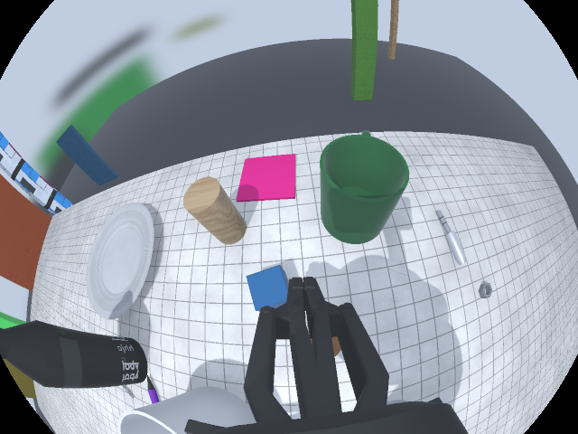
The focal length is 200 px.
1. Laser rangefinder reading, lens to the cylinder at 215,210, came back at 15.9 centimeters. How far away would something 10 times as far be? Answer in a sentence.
That would be 159 centimeters.
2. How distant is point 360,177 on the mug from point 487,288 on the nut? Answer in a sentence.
I get 20.4 centimeters.
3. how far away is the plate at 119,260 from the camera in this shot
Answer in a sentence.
The camera is 21.8 centimeters from the plate at 119,260.
